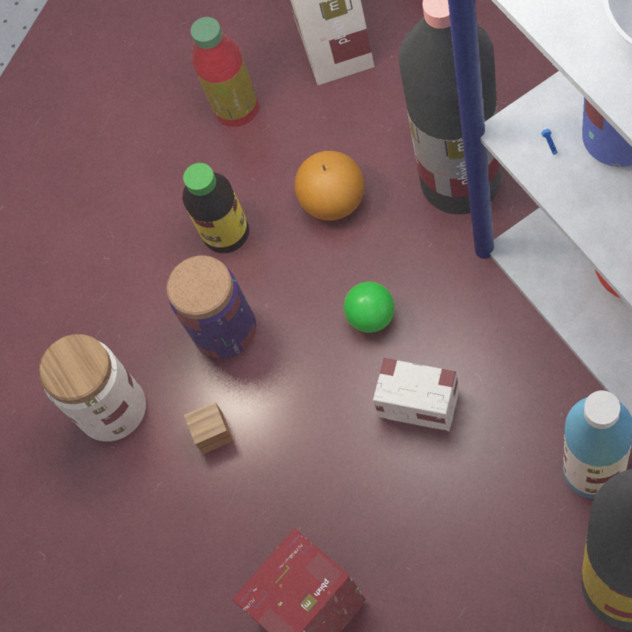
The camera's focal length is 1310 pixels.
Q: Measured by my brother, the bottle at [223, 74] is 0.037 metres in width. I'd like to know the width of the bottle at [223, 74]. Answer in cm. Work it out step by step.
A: Actual size = 3.7 cm (from the question)
There's nothing to calculate: the width is 3.7 cm.
